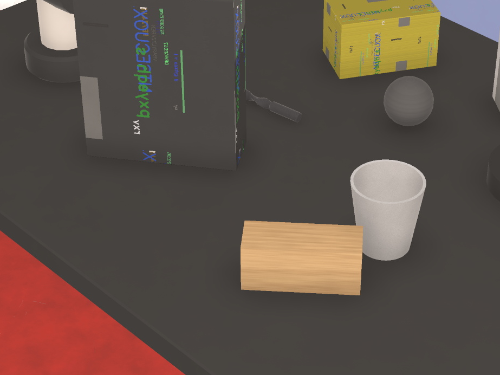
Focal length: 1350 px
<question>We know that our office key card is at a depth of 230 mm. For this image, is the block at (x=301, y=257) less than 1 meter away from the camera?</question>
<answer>No.</answer>
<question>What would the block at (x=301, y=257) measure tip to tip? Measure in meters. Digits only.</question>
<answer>0.11</answer>
